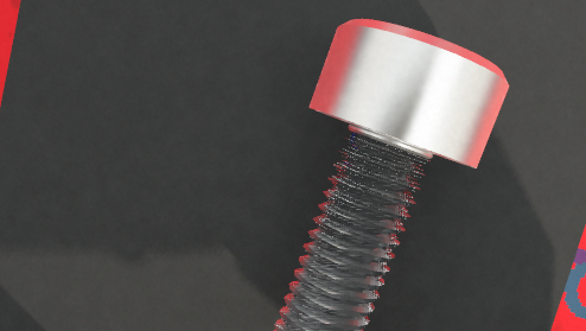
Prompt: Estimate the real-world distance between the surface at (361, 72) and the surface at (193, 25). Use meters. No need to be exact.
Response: Around 0.03 m, point to point.

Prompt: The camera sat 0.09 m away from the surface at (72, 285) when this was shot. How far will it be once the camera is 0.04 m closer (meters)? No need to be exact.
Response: That would be 0.05 m.

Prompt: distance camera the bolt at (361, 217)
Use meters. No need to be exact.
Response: The camera is 0.07 m from the bolt at (361, 217).

